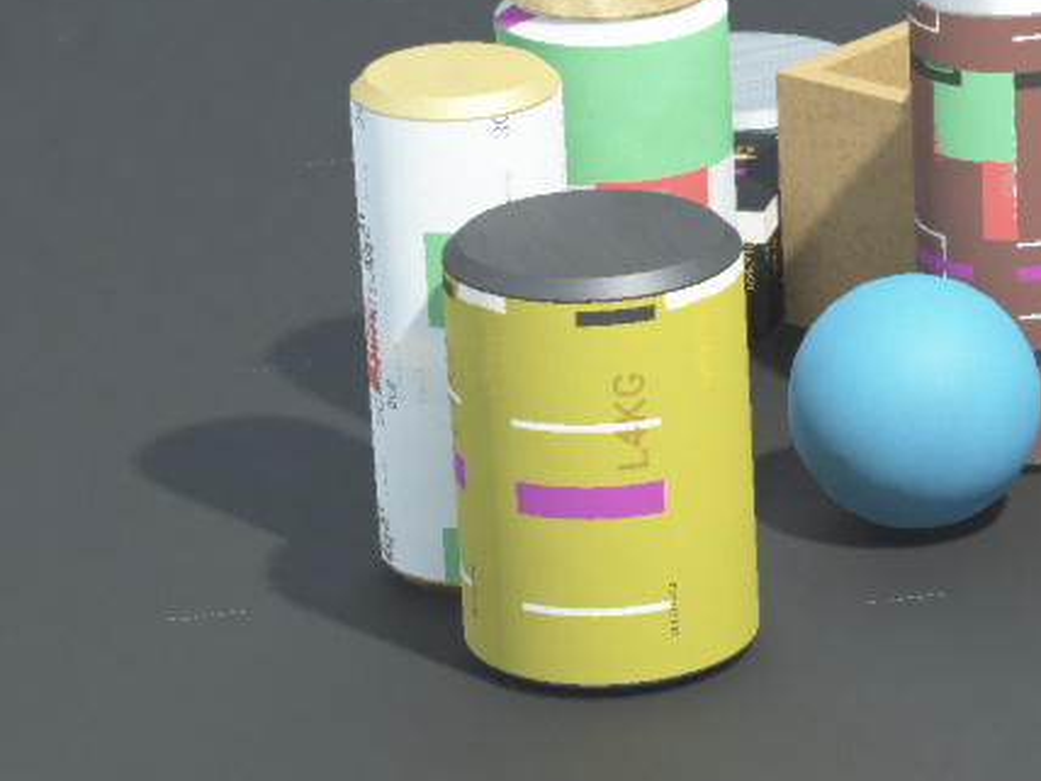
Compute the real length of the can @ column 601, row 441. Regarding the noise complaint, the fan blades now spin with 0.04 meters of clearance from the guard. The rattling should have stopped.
I make the can @ column 601, row 441 about 0.13 meters.
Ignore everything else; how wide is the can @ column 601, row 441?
Probably around 0.07 meters.
